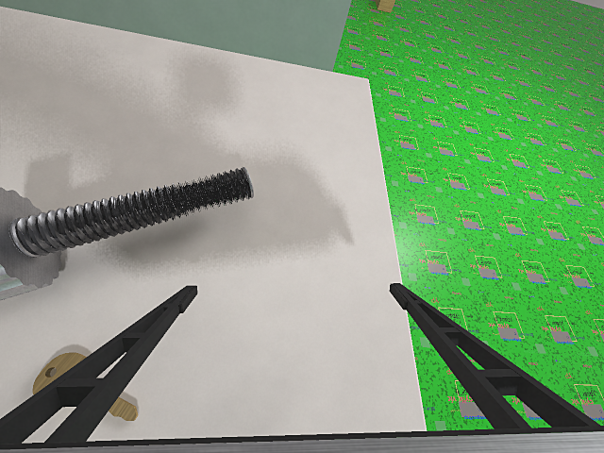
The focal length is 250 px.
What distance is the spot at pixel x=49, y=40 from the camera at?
About 21.5 cm.
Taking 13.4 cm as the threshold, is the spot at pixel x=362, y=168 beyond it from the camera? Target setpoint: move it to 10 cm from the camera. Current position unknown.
Yes.
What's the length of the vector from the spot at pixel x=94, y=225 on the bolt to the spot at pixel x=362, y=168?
About 17.9 cm.
